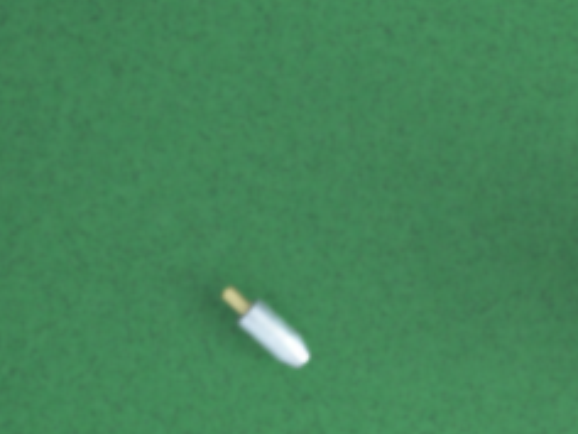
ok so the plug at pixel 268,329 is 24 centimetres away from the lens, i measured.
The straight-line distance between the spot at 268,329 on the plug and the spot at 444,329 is 8.4 centimetres.
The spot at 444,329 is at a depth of 26.8 centimetres.
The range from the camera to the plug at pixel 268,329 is 24 centimetres.
